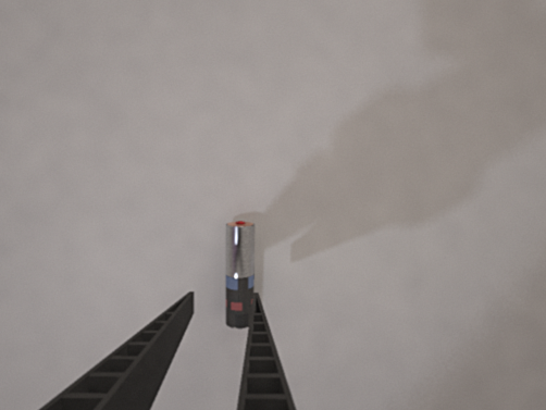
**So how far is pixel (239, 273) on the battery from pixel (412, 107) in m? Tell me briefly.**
Going straight from pixel (239, 273) on the battery to pixel (412, 107) covers 0.153 metres.

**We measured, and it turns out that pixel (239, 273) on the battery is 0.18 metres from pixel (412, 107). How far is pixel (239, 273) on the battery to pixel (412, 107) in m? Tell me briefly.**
The segment joining pixel (239, 273) on the battery and pixel (412, 107) has a length of 0.18 metres.

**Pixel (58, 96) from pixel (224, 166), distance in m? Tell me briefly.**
The vector from pixel (58, 96) to pixel (224, 166) has a length of 0.129 metres.

